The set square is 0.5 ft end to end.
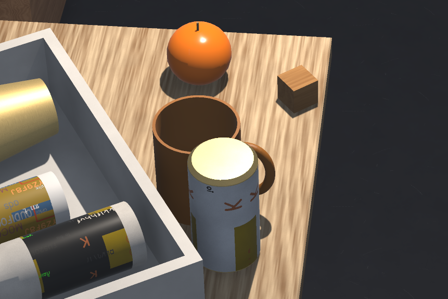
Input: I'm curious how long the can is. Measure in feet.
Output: I'd put the can at 0.4 ft.
